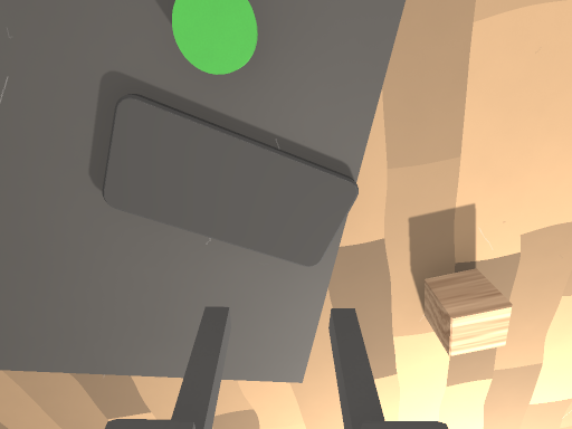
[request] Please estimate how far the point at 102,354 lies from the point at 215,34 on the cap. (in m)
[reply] Measured in 3D, the distance from the point at 215,34 on the cap to the point at 102,354 is 0.282 m.
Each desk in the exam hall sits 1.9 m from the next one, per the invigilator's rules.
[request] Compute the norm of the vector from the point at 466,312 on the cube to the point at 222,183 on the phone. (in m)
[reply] Straight-line distance, the point at 466,312 on the cube to the point at 222,183 on the phone: 0.193 m.
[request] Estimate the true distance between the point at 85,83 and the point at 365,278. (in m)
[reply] Going straight from the point at 85,83 to the point at 365,278 covers 0.234 m.
